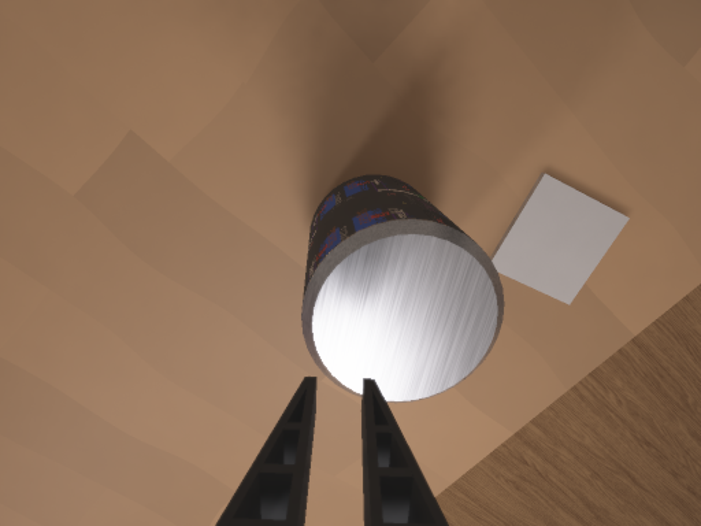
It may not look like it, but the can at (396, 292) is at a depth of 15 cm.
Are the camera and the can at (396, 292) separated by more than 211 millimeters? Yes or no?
no
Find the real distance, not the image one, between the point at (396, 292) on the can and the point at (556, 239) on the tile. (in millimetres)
roughly 162 millimeters
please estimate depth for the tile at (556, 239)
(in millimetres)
roughly 264 millimeters
